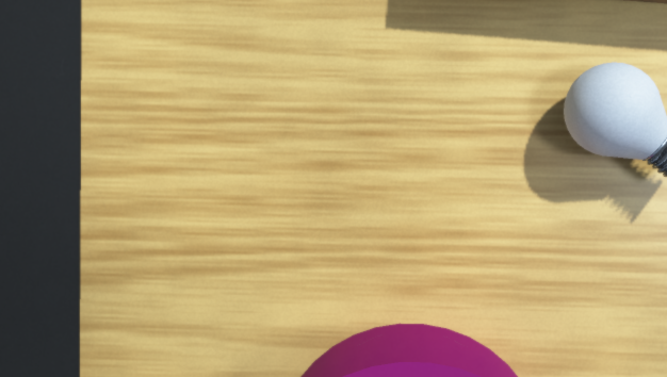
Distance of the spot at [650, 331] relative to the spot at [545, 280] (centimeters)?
approximately 4.1 centimeters
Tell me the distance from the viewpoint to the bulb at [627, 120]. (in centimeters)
approximately 22.2 centimeters
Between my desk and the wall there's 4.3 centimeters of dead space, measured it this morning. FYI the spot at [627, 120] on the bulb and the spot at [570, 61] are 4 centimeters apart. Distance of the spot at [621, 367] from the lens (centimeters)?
approximately 26.5 centimeters
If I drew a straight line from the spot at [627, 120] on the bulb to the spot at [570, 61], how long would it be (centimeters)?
4 centimeters
